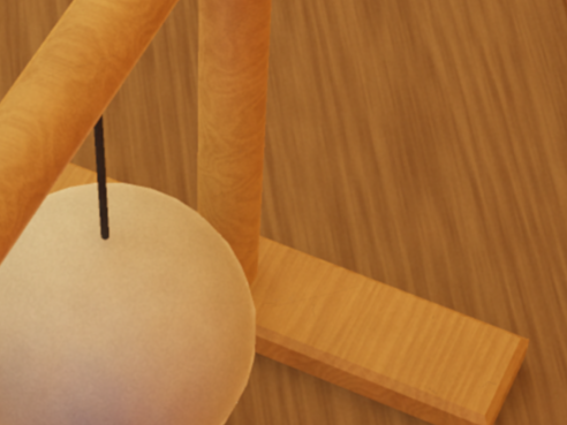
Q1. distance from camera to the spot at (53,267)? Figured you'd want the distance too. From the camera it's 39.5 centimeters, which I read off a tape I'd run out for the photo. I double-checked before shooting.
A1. 39.5 centimeters.

